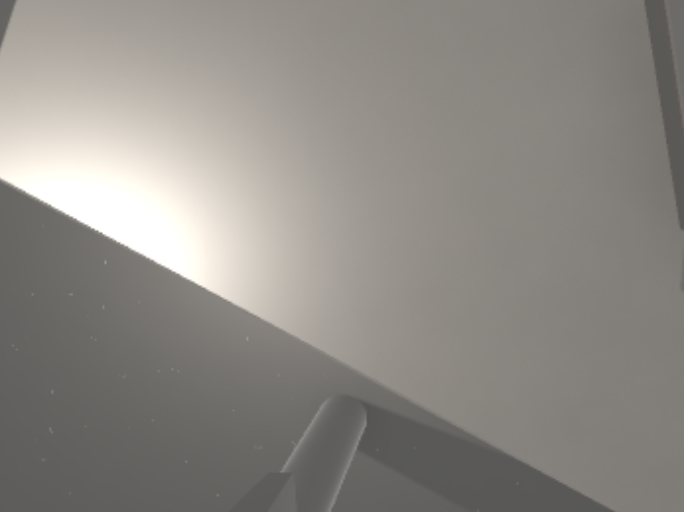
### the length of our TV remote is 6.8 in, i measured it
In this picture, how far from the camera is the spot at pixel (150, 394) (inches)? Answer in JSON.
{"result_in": 49.6}

